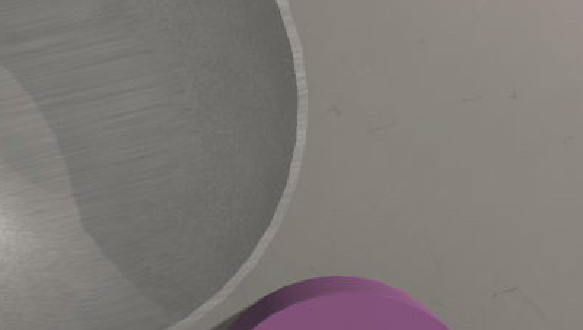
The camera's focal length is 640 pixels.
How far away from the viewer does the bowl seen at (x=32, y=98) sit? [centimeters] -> 23.5 centimeters
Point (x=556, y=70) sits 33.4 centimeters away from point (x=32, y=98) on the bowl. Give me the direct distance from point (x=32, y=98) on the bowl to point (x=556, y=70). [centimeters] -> 33.4 centimeters
